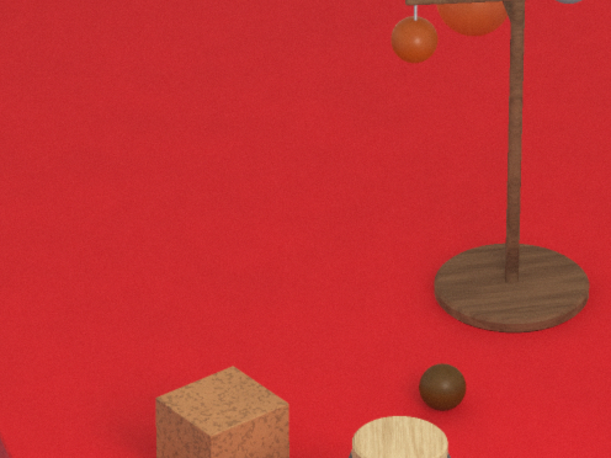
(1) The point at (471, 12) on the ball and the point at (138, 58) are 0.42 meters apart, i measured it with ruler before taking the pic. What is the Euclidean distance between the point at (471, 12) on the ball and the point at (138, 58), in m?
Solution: Using the given value, 0.42 meters.
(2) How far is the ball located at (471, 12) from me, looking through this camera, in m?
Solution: That's 3.87 meters.
